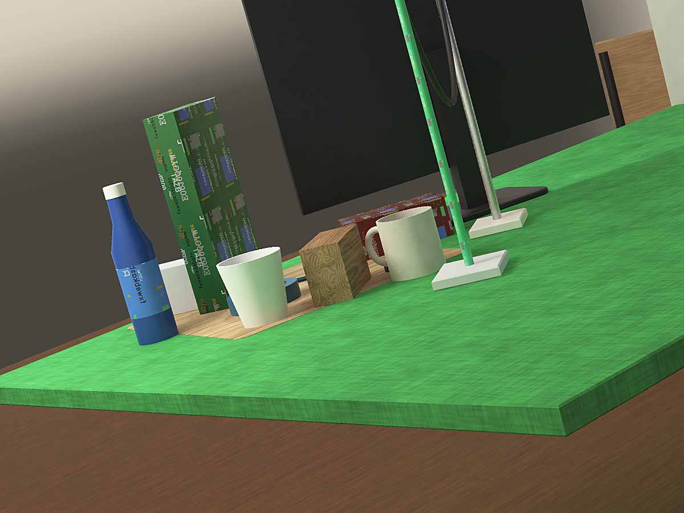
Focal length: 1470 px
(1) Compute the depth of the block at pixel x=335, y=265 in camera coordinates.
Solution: Its depth is about 2.01 m.
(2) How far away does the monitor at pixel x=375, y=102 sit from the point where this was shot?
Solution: 2.43 m.
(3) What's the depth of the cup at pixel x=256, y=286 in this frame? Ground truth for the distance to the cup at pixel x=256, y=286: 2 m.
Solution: You said it's 2 m.
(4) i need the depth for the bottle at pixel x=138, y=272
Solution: That's 2.1 m.
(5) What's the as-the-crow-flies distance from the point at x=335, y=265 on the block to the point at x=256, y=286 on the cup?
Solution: Straight line: 0.11 m.
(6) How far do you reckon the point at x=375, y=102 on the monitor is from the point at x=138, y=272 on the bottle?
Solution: It comes to 0.57 m.
